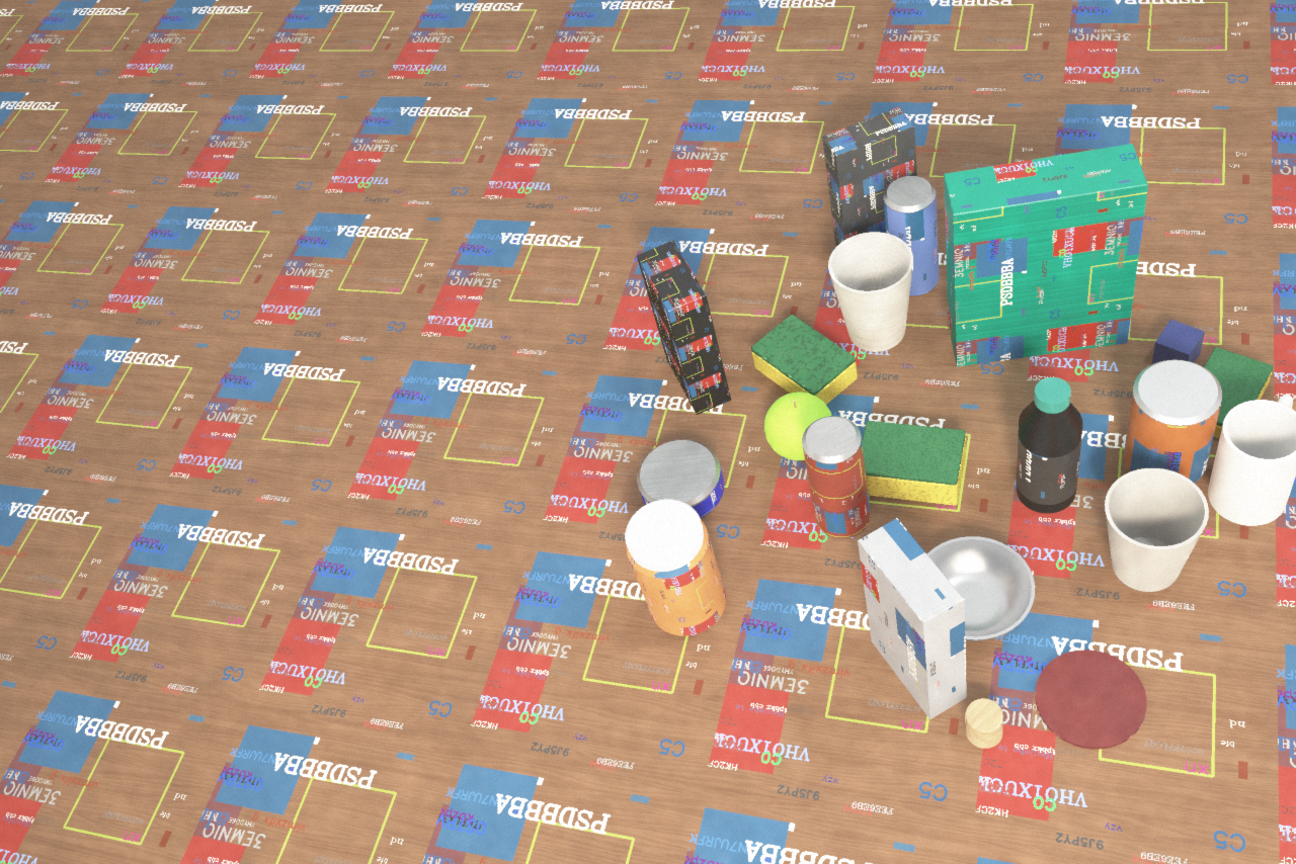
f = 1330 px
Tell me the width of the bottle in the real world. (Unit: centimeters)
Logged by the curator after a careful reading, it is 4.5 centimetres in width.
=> 4.5cm
